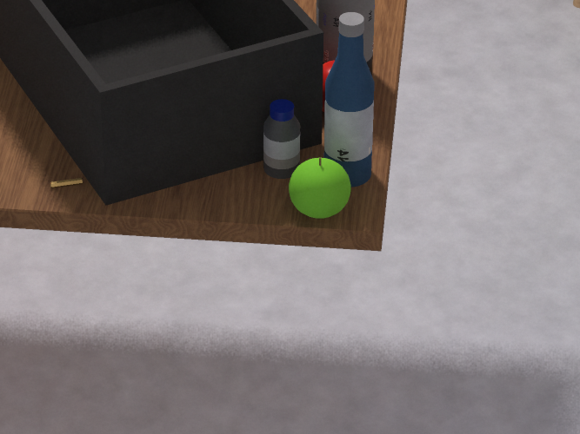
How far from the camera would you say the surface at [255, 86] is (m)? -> 2.98 m
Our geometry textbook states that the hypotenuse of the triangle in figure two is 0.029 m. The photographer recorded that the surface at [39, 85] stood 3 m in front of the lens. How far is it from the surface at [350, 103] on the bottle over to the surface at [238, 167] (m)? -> 0.18 m
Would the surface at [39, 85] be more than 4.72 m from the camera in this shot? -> no
